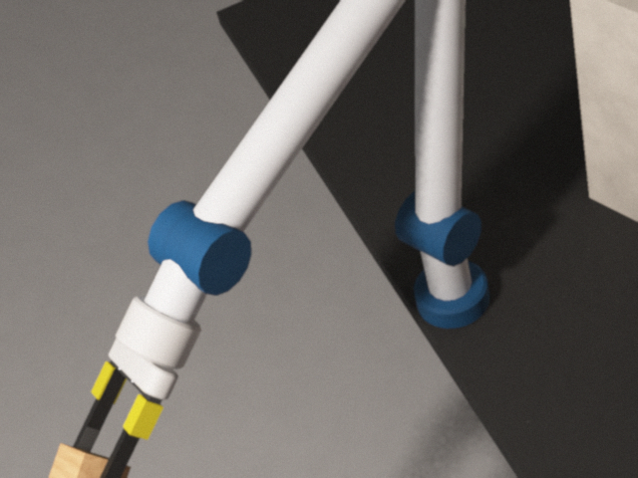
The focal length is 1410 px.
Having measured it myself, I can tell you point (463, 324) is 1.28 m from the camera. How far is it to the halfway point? It works out to 0.64 m.
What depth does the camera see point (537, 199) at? The distance between the lens and point (537, 199) is 1.37 m.
